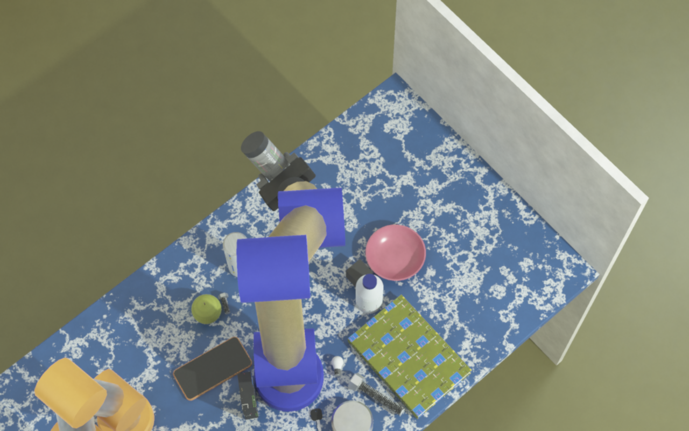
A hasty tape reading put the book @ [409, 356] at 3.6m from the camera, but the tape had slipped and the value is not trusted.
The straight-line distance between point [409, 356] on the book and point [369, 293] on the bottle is 0.16m.
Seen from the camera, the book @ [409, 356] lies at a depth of 2.56m.
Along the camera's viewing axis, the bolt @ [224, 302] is 2.62m out.
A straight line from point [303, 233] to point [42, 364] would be 0.75m long.
